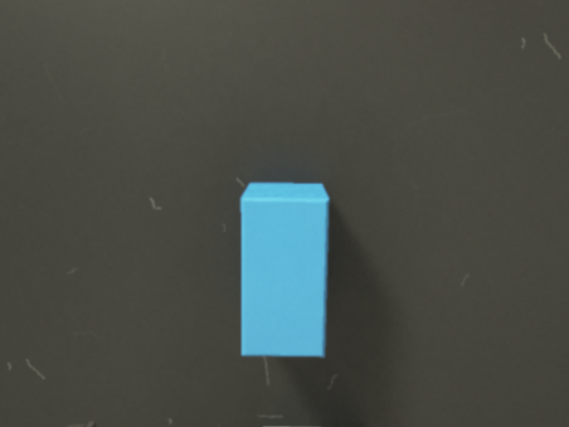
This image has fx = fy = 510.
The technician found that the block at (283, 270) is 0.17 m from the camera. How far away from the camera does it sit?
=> In camera coordinates, the block at (283, 270) has a depth of 0.17 m.
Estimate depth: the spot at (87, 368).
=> The spot at (87, 368) sits 0.22 m from the camera.
